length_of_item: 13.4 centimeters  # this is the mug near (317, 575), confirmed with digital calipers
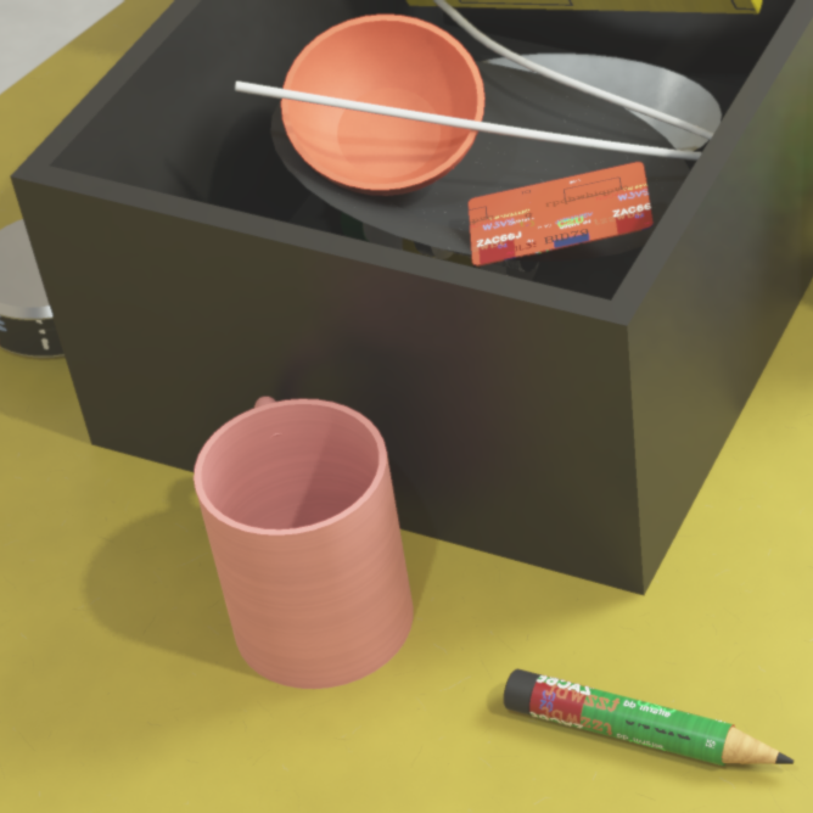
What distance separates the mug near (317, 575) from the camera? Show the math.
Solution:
Actual size = 13.4 cm (given)
Edge pixels: (279, 401), (328, 687)
Size in the image = sqrt((328 - 279)^2 + (687 - 401)^2) = 290 px
Focal length ≈ 2300 px
Distance from the camera = focal length * actual size / size in the image = 2300 * 13.4 / 290 = 106.3 cm
